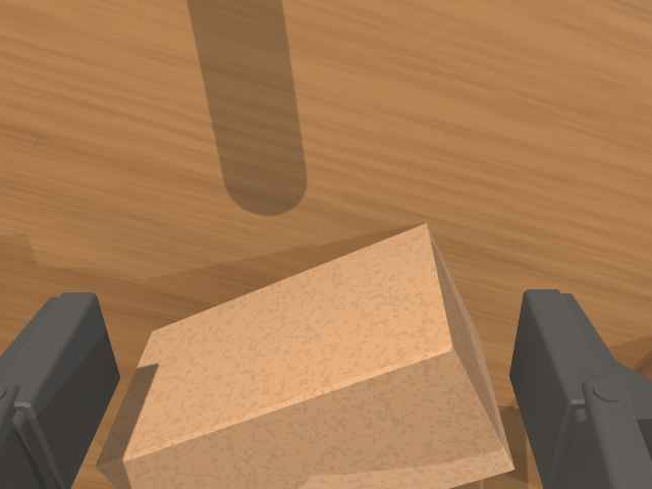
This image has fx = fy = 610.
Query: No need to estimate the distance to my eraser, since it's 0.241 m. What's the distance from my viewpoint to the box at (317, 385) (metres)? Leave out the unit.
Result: 0.13
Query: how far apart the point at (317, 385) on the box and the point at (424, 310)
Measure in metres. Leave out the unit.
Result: 0.028
